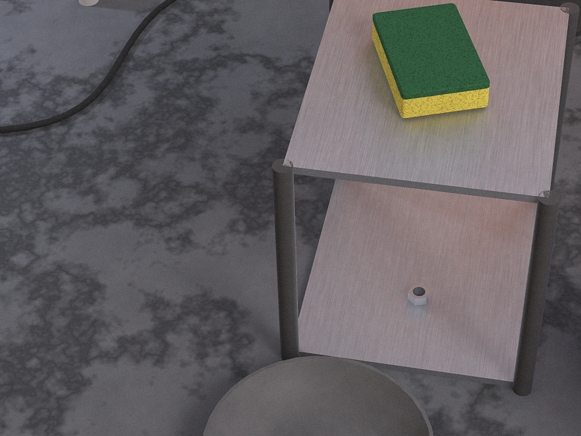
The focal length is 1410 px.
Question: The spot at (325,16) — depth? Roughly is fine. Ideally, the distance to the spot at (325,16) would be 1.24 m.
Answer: 1.5 m

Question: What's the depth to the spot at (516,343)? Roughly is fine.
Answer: 1.16 m

